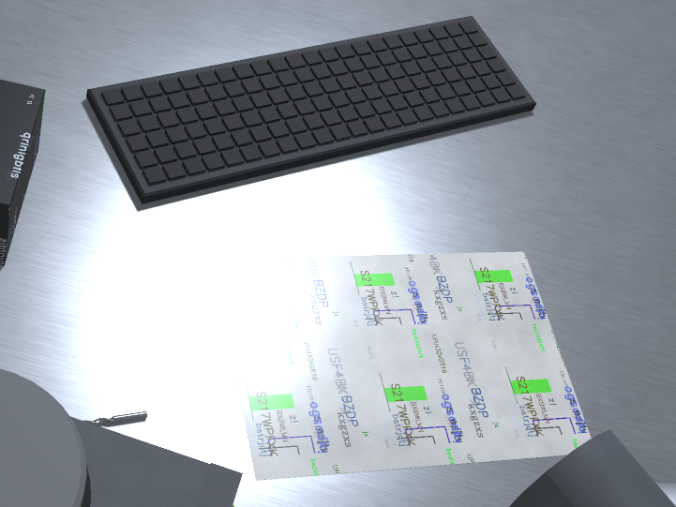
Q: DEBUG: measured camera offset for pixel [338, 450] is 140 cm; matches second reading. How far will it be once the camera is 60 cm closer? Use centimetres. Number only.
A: 80
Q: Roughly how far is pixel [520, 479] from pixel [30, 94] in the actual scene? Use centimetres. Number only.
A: 68.9
